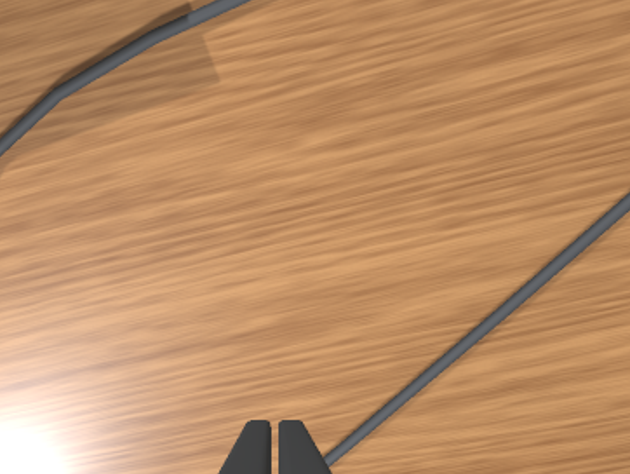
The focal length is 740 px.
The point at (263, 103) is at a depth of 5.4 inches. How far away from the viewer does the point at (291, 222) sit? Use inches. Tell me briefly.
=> 5.7 inches from the camera.
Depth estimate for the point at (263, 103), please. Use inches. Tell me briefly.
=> The answer is 5.4 inches.
